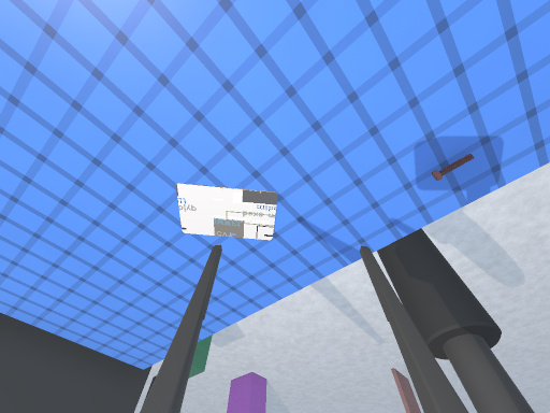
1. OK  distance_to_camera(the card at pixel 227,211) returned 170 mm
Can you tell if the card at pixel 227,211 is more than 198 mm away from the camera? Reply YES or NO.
NO
